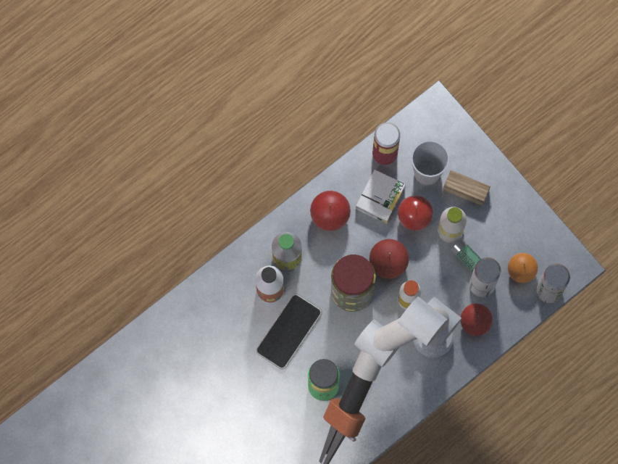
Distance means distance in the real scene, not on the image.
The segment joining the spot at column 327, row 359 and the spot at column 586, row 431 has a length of 0.96 meters.
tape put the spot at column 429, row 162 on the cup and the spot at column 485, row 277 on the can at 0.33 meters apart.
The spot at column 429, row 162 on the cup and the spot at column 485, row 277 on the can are 0.33 meters apart.
